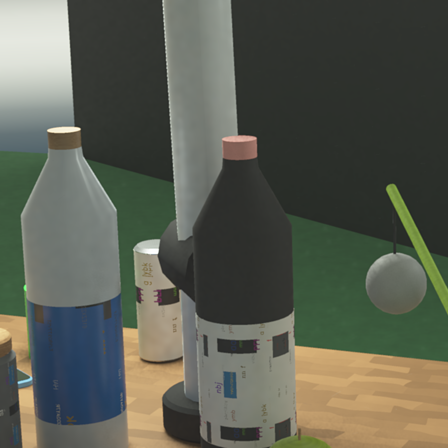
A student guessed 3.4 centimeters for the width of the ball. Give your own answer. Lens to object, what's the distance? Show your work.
Real size ≈ 4.7 cm
Endpoints: (366, 283), (426, 283)
Apparent size = 426 - 366 = 60 px
Focal length ≈ 1420 px
Distance from the camera = focal length · real size / apparent size = 1420 · 4.7 / 60 = 111.2 cm
